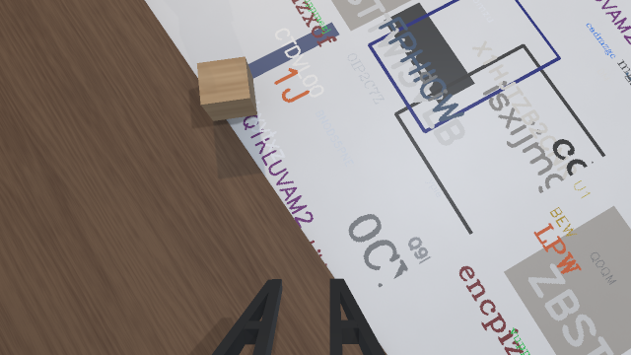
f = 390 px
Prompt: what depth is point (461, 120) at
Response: That's 0.212 meters.

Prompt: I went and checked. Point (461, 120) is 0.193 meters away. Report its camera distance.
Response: The camera is 0.193 meters from point (461, 120).

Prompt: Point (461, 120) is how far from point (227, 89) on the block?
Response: 0.115 meters

